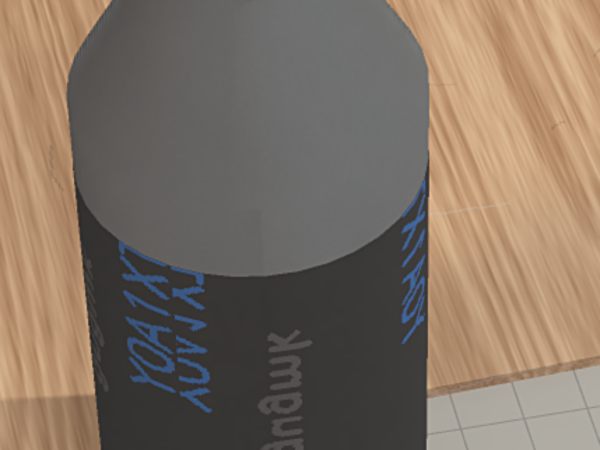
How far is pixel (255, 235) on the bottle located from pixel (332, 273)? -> 1.7 centimetres.
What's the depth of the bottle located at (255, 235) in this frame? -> 50.7 centimetres.
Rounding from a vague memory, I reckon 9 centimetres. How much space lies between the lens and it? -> 50.7 centimetres.
